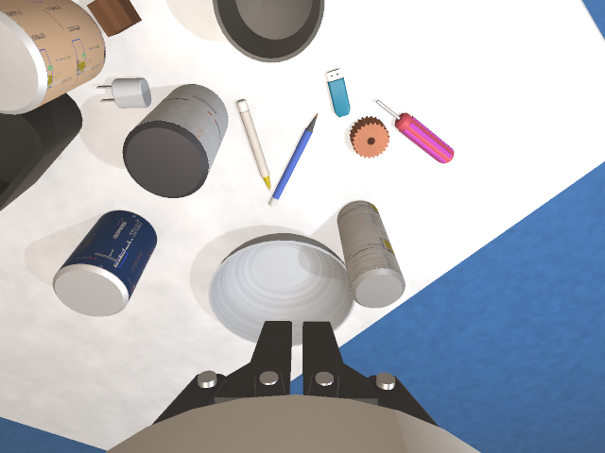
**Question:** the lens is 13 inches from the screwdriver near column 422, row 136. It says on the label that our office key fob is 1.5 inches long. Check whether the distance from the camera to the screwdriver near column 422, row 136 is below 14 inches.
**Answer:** Yes.

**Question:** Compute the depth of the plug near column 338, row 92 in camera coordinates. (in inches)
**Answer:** 12 inches.

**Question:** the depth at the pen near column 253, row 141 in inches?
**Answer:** 13 inches.

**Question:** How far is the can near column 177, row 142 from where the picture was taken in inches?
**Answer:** 9 inches.

